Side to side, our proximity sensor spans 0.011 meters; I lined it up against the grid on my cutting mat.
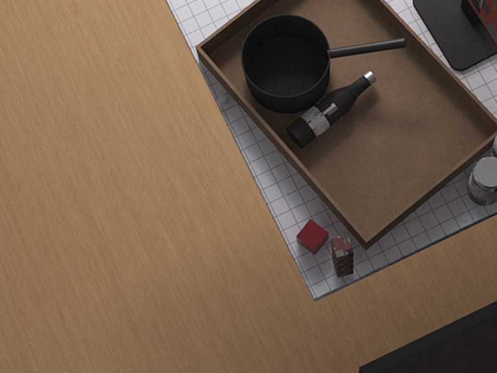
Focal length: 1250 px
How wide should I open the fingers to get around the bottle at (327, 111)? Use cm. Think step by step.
Depth ≈ 281.3 cm
Edge pixels: (324, 97), (341, 117)
Apparent size = √((341 - 324)² + (117 - 97)²) = 26 px
Actual size = depth × apparent size / focal length = 281.3 × 26 / 1250 = 5.9 cm
